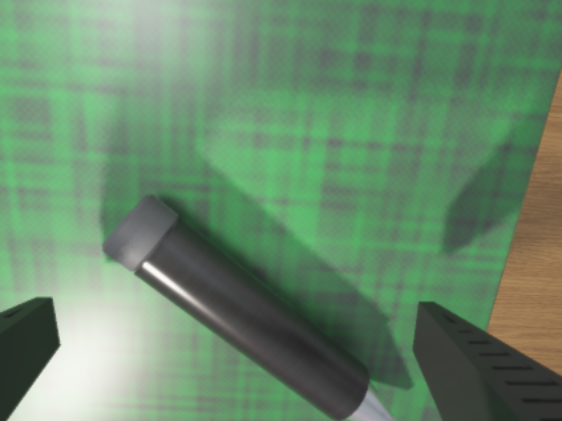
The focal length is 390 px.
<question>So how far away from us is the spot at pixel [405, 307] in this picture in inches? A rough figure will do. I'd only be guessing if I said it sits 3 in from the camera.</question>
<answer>Around 5 in</answer>
